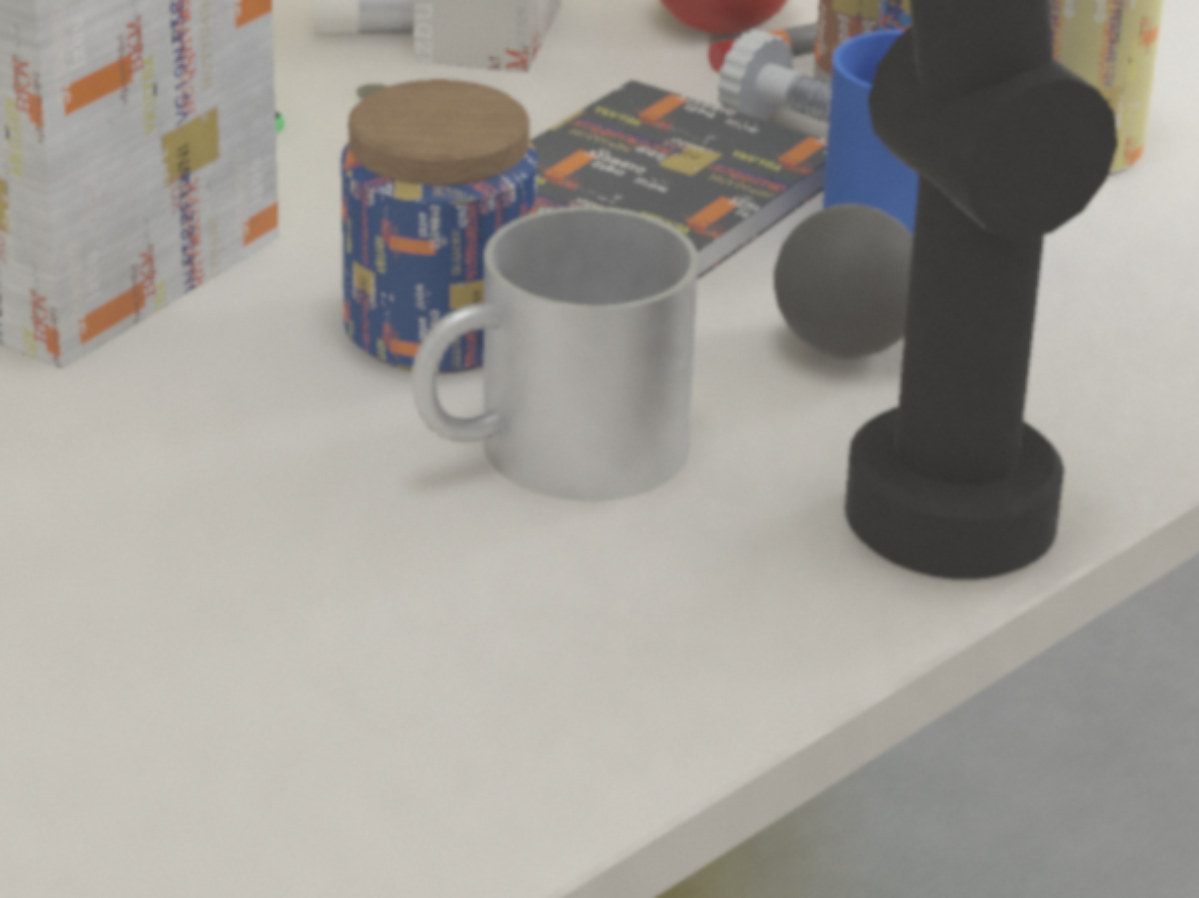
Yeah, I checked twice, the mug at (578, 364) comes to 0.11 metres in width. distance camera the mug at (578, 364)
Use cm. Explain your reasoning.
Physical size = 11.0 cm (from the question)
Endpoints: (419, 345), (694, 358)
Apparent size = √((694 - 419)² + (358 - 345)²) = 275 px
Focal length ≈ 2690 px
Depth = focal length · physical size / apparent size = 2690 · 11.0 / 275 = 107.6 cm
